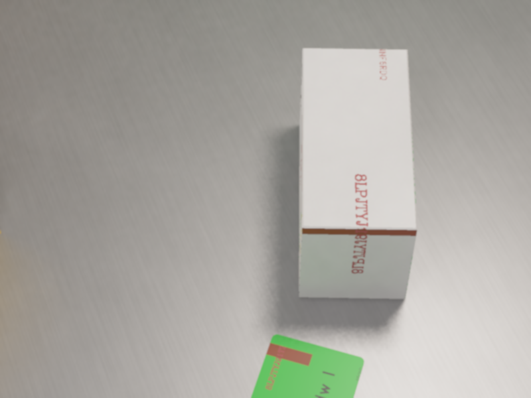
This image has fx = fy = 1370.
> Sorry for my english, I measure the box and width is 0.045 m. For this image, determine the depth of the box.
0.539 m.
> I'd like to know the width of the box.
0.045 m.
